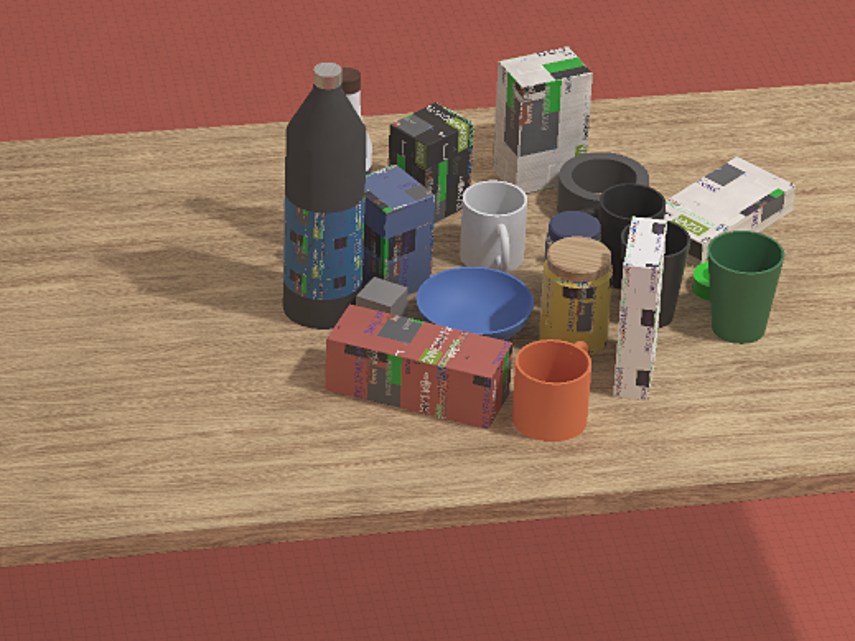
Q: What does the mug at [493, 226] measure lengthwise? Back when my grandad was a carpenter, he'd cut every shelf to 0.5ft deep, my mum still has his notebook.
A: The overall length of the mug at [493, 226] works out to 0.3ft.
